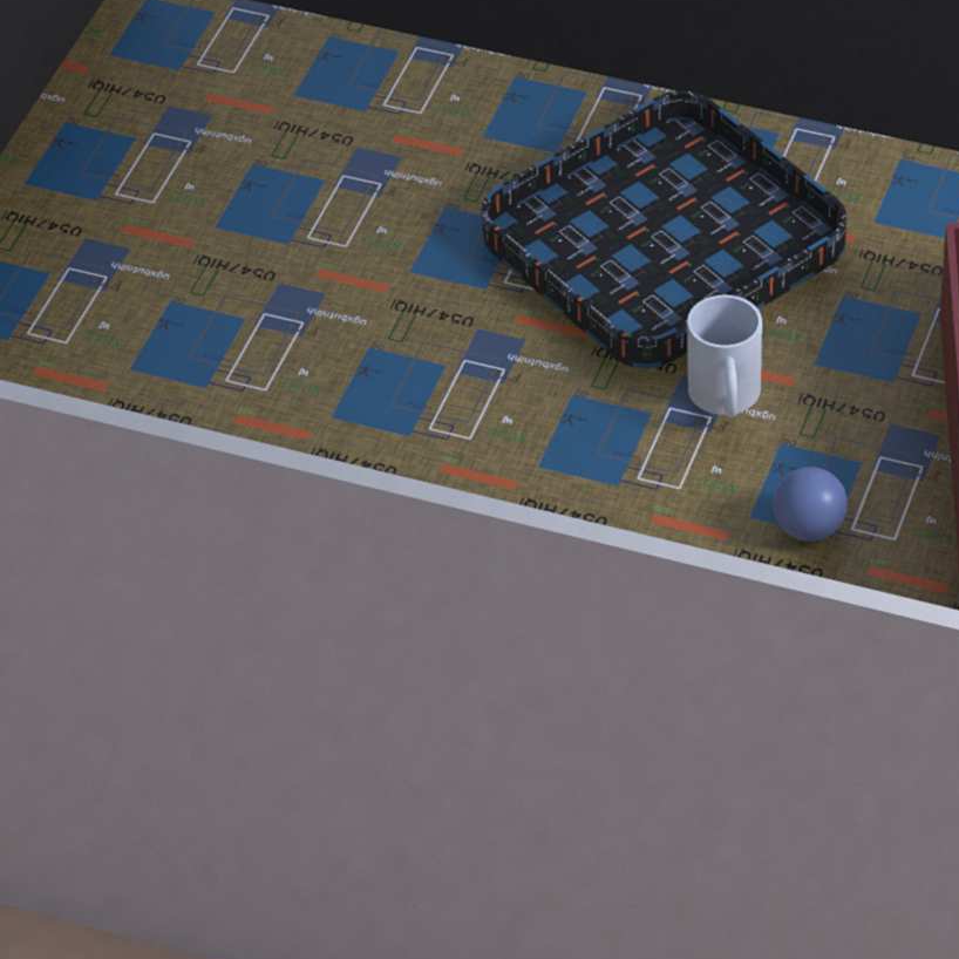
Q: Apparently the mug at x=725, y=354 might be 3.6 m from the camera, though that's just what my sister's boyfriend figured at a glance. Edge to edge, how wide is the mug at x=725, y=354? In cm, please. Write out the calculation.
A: Distance from the camera: about 335.6 cm
Endpoints: (688, 356), (760, 356)
Span in the image = 760 - 688 = 72 px
Focal length: about 3650 px
Actual span = distance from the camera * span in the image / focal length = 335.6 * 72 / 3650 = 6.6 cm
